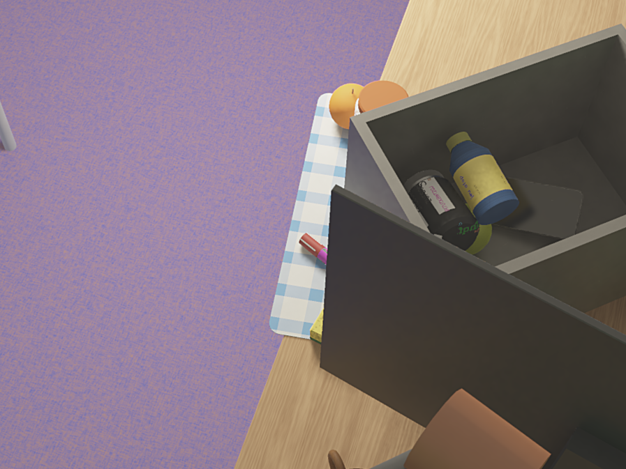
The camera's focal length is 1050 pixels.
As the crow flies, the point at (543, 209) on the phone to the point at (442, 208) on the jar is 7.3 inches.
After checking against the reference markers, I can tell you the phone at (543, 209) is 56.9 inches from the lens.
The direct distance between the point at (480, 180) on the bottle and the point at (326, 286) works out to 12.7 inches.
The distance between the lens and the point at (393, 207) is 49.3 inches.
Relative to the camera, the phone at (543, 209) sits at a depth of 56.9 inches.
